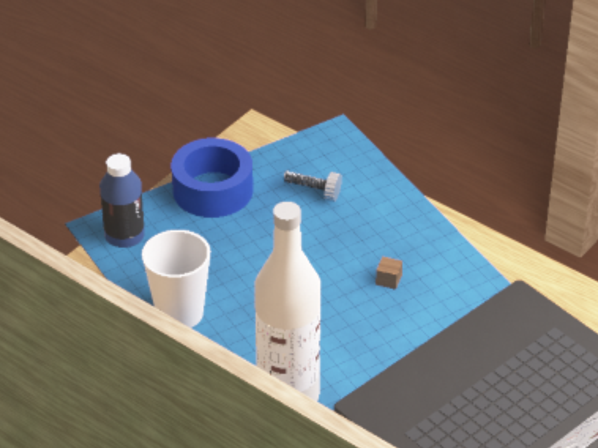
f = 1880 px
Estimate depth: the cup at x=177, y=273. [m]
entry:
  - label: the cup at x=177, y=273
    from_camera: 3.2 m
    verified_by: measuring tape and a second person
3.2 m from the camera.
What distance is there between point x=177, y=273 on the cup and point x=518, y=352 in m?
Straight line: 0.59 m.
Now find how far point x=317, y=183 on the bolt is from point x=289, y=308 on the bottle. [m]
It comes to 0.58 m.
